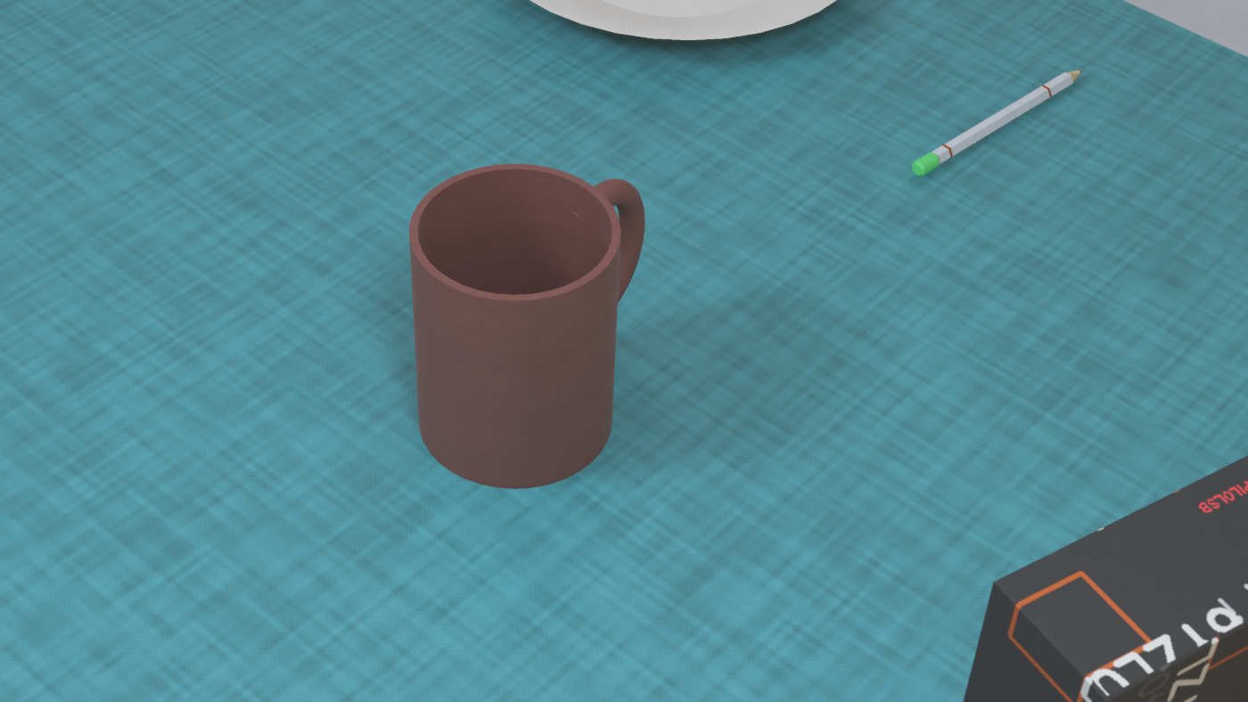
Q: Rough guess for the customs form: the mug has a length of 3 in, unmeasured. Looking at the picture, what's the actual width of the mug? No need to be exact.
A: 3 in
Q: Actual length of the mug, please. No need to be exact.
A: 5 in
